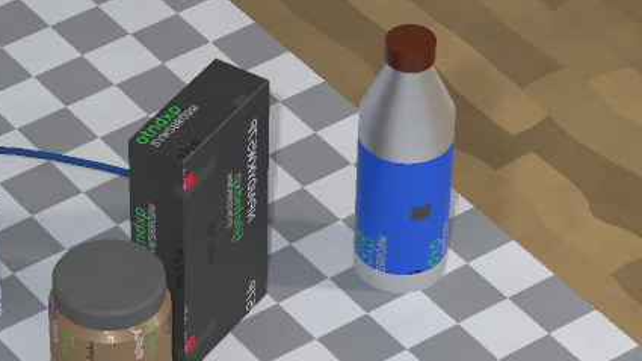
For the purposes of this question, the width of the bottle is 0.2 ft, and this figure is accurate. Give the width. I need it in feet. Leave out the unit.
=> 0.2
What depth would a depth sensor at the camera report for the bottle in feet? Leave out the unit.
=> 6.8
